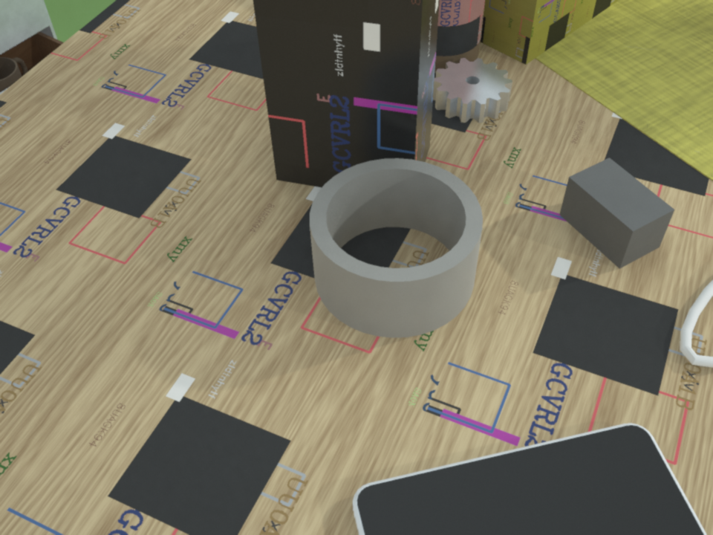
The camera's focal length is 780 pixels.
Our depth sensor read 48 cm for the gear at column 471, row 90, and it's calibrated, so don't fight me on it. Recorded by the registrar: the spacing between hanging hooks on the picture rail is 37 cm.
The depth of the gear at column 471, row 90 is 48 cm.
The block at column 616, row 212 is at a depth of 39 cm.
